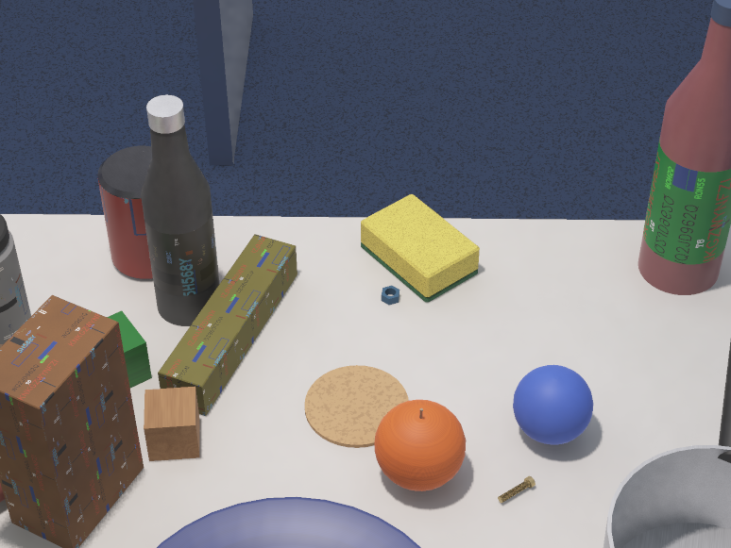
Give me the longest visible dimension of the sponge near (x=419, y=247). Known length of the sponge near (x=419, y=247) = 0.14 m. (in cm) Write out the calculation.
Physical span = 14.0 cm (as stated)
There's nothing to calculate: the length is 14.0 cm.
